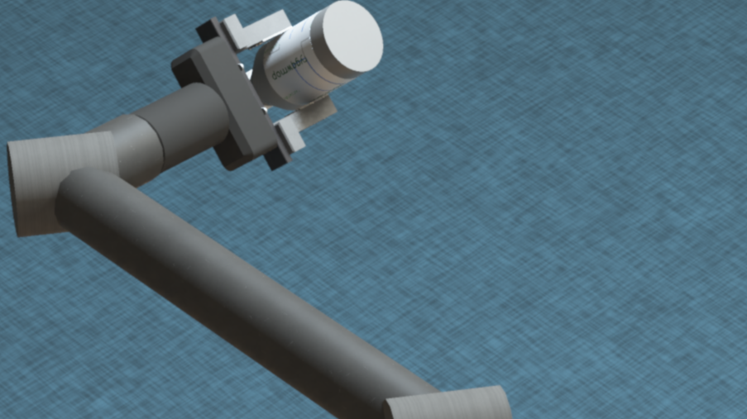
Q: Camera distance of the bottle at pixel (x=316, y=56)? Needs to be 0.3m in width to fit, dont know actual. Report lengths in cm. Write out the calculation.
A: Real size ≈ 5.1 cm
Edges: (297, 24), (334, 89)
Size in the image = sqrt((334 - 297)^2 + (89 - 24)^2) = 75 px
Focal length ≈ 3260 px
Depth = focal length * real size / size in the image = 3260 * 5.1 / 75 = 221.7 cm
